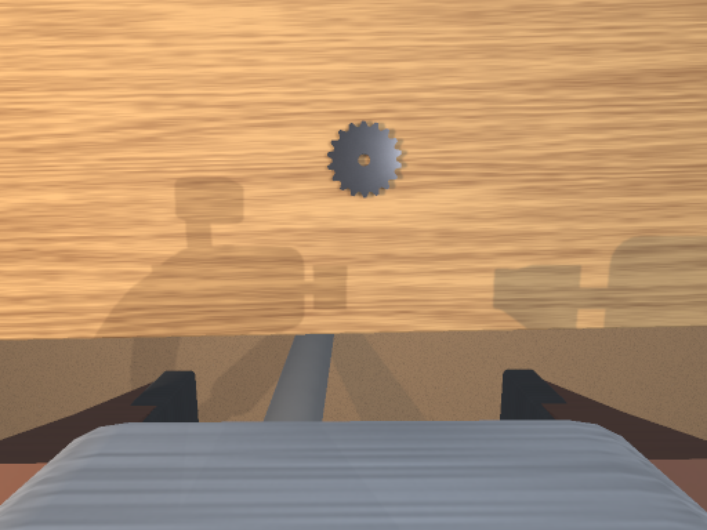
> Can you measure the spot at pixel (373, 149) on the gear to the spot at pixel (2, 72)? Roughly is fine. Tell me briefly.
I get 0.28 m.
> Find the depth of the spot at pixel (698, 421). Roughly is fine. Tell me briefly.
Roughly 1.27 m.
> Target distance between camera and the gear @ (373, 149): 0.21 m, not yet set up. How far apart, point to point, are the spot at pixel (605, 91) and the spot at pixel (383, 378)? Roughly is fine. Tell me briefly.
I get 1.07 m.
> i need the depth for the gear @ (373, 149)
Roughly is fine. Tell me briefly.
0.3 m or so.
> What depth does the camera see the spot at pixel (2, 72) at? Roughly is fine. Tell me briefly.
Around 0.3 m.
